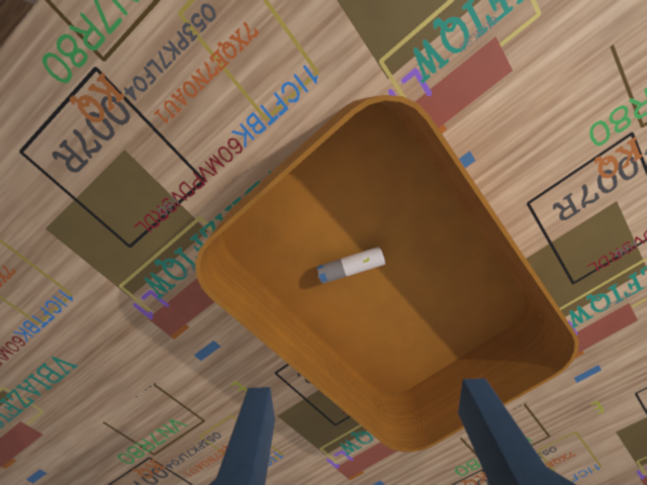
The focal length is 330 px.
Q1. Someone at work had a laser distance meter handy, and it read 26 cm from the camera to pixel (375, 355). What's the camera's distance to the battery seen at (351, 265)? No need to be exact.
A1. 22 cm

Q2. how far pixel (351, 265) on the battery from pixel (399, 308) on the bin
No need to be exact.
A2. 6 cm

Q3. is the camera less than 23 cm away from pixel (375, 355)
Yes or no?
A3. no

